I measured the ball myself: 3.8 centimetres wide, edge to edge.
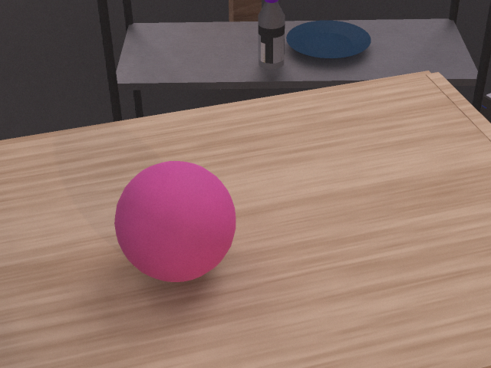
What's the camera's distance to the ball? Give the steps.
True span = 3.8 cm, as given
Edges: (114, 221), (235, 221)
Span in the image = 235 - 114 = 121 px
Focal length: about 800 px
Depth = focal length * true span / span in the image = 800 * 3.8 / 121 = 25.1 cm
